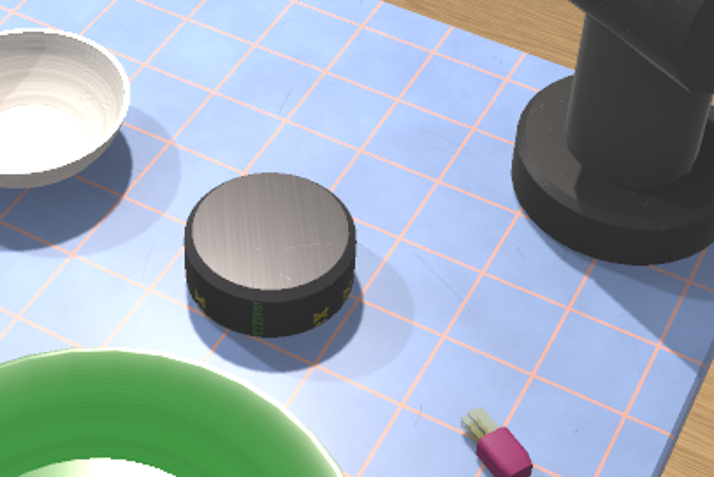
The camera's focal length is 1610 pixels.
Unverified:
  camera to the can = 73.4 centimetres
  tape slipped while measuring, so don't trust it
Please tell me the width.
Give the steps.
Distance ≈ 78.2 cm
Edge pixels: (185, 255), (354, 255)
Size in pixels = 354 - 185 = 169 px
Physical size = distance · size in pixels / focal length = 78.2 · 169 / 1610 = 8.2 cm
